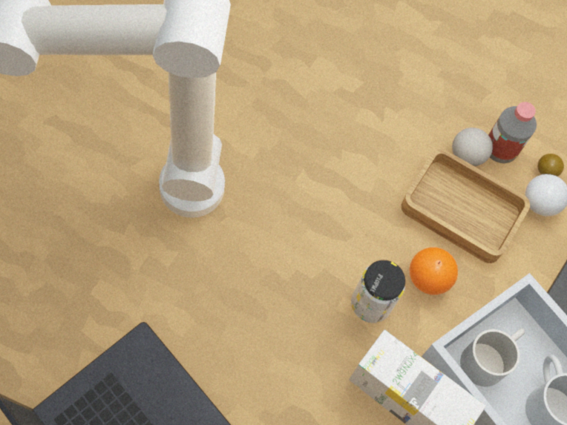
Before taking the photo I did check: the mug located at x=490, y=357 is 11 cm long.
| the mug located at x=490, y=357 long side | 11 cm |
